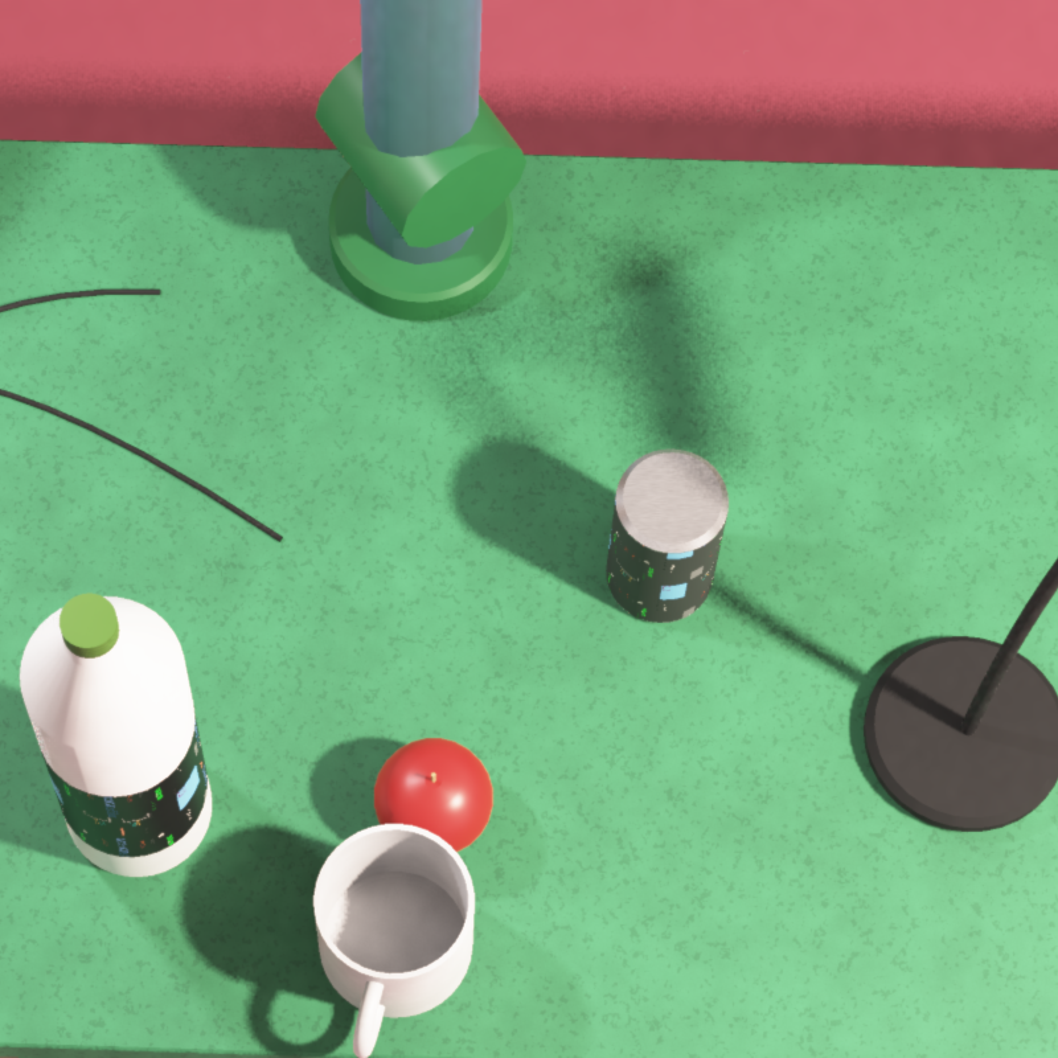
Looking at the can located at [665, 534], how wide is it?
Edge to edge, the can located at [665, 534] spans 6 centimeters.
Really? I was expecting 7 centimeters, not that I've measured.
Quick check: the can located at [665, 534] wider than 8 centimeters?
No.
